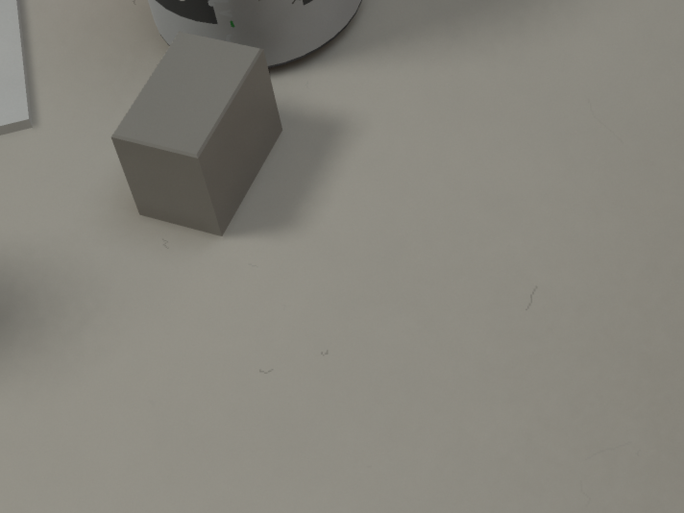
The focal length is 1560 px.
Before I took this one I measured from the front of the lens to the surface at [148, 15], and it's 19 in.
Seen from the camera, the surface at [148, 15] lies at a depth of 19 in.
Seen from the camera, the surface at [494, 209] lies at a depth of 16.5 in.
